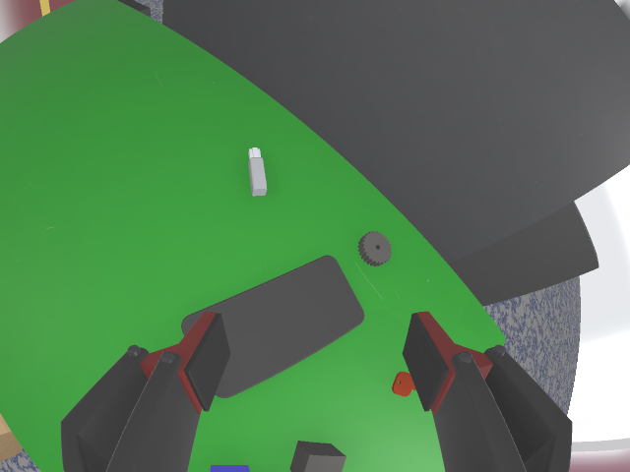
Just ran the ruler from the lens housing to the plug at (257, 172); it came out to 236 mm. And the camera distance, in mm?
236 mm
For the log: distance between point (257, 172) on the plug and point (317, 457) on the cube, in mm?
259 mm
